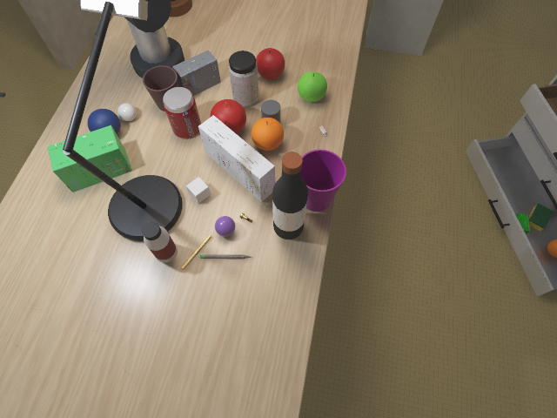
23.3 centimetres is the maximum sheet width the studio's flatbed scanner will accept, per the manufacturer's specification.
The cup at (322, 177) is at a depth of 79.9 centimetres.
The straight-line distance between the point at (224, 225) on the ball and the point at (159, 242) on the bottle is 12.5 centimetres.
